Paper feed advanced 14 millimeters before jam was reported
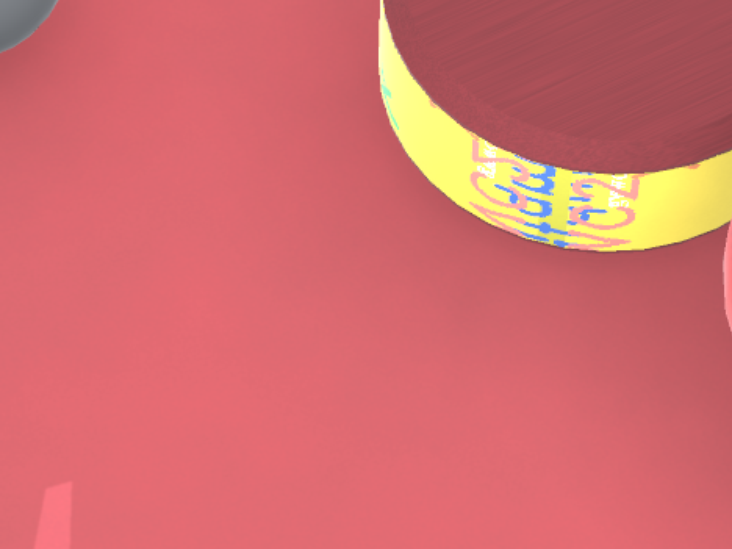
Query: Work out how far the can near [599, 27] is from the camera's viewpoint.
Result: I'd say 691 millimeters.
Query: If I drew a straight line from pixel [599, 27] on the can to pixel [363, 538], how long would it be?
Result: Roughly 104 millimeters in a straight line.
